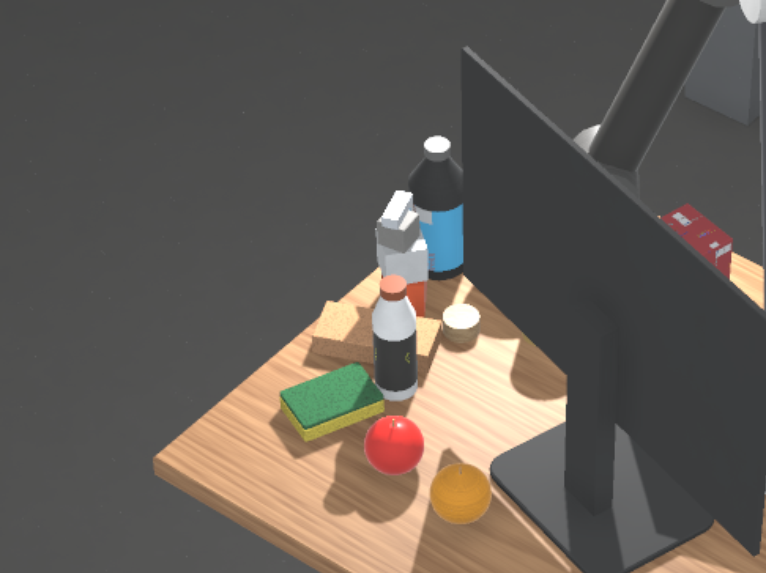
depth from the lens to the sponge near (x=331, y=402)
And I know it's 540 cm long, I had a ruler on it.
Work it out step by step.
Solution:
540 cm can't be right, so I'll go by the picture.
Actual size ≈ 10.4 cm
Edges: (288, 418), (373, 385)
Size in pixels = √((373 − 288)² + (418 − 385)²) = 91 px
Focal length ≈ 2910 px
Distance from the camera = focal length × actual size ÷ size in pixels = 2910 × 10.4 ÷ 91 = 332.6 cm
